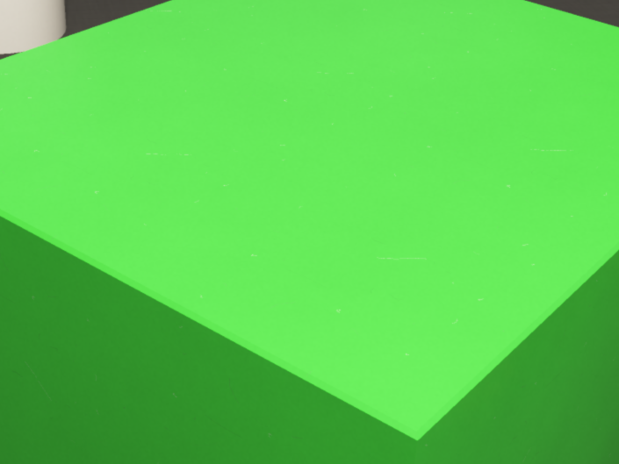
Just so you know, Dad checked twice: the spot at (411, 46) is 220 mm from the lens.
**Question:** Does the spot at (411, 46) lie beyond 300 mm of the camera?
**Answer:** Nope.

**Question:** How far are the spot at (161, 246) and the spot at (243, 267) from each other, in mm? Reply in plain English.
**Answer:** The Euclidean distance from the spot at (161, 246) to the spot at (243, 267) measures 12 mm.

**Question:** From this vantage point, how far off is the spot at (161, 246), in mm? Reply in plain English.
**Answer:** The camera is separated from the spot at (161, 246) by 153 mm.

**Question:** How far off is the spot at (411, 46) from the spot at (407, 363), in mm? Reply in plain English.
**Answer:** In the real scene, the spot at (407, 363) and the spot at (411, 46) are separated by 102 mm, point to point.

